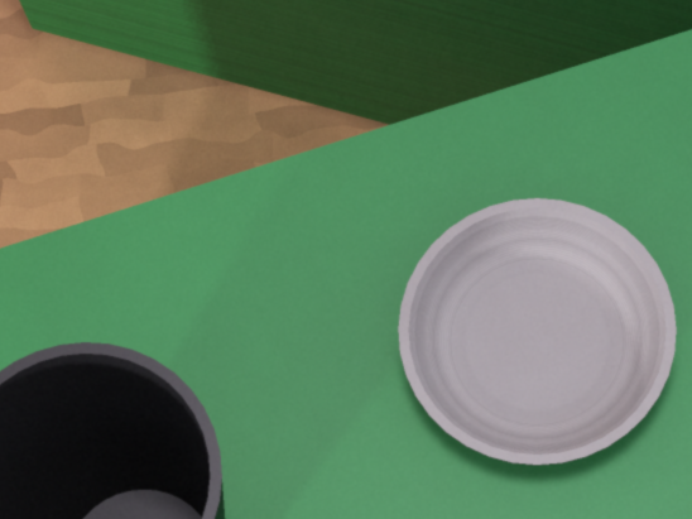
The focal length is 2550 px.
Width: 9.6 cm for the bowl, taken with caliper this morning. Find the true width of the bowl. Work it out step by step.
Real size ≈ 9.6 cm (as stated)
No estimate is needed, so the answer is 9.6 cm.
